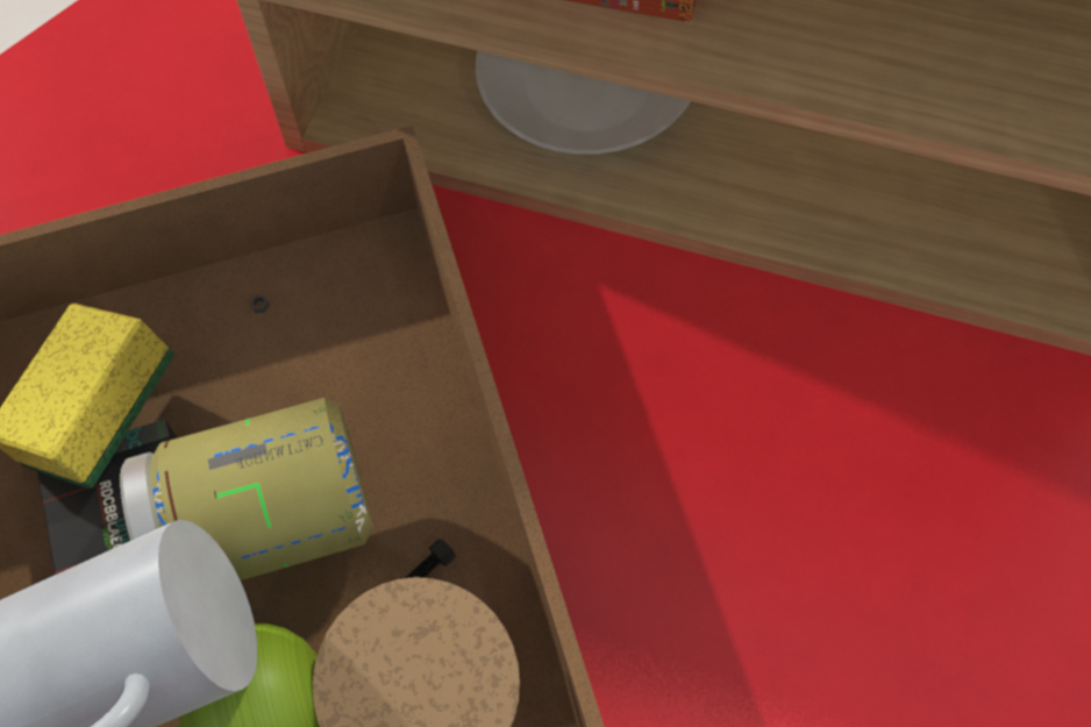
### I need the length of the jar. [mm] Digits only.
113

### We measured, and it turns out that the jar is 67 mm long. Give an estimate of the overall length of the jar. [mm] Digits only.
67

